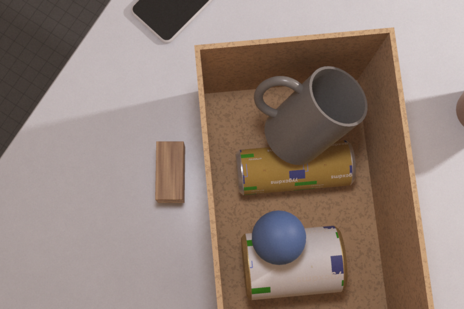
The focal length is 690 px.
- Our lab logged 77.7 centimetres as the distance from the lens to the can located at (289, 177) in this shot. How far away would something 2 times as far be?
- 155.4 centimetres
